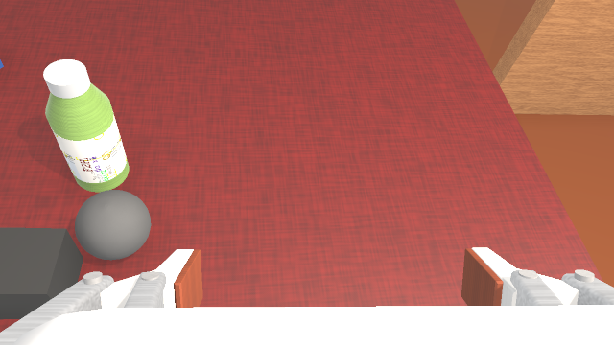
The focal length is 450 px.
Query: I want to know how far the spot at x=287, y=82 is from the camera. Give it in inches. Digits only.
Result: 22
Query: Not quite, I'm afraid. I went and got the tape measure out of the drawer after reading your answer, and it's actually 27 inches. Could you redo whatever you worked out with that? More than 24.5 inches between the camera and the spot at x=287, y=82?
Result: Yes
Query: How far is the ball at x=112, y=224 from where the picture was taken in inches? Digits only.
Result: 17
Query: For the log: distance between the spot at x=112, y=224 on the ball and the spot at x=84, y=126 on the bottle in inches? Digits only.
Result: 4
